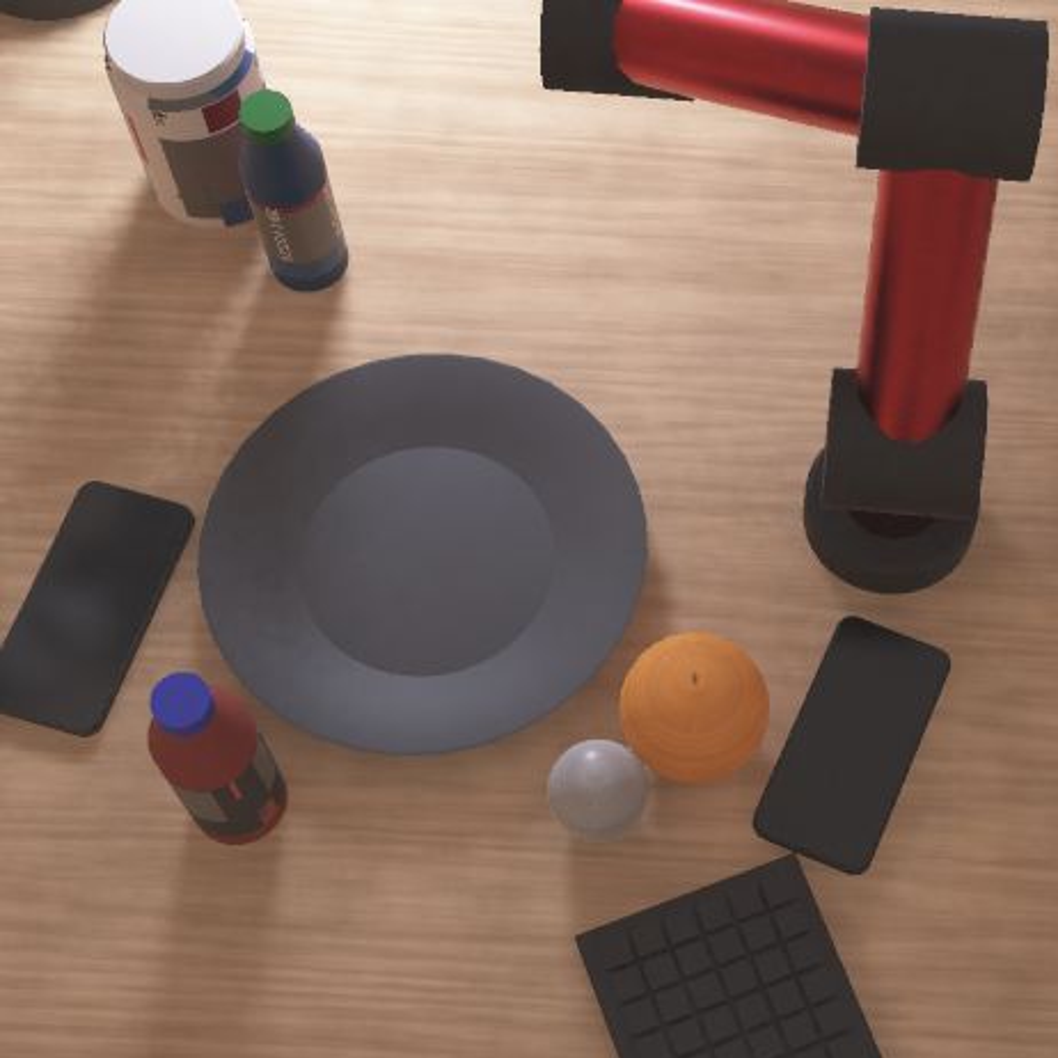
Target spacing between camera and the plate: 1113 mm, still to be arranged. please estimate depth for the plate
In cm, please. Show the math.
Actual size: about 26.2 cm
Endpoints: (200, 554), (646, 554)
Size in pixels = 646 - 200 = 446 px
Focal length: about 2040 px
Distance from the camera = focal length * actual size / size in pixels = 2040 * 26.2 / 446 = 119.8 cm
